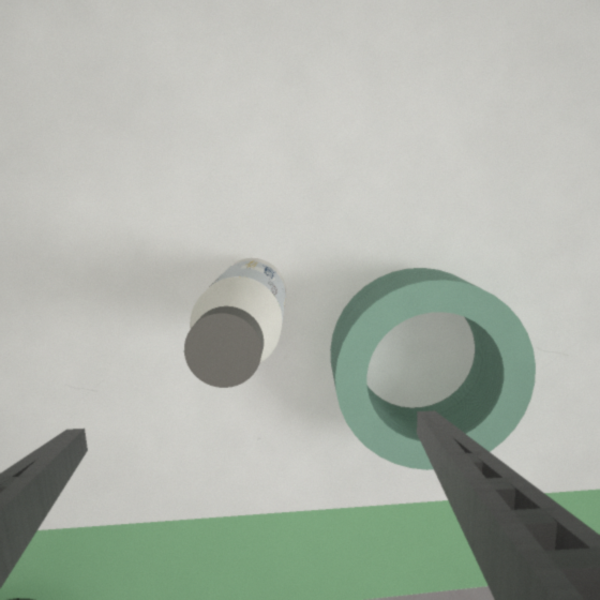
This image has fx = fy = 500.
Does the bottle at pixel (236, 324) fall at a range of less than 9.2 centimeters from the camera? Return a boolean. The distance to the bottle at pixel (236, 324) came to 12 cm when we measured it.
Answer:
False.
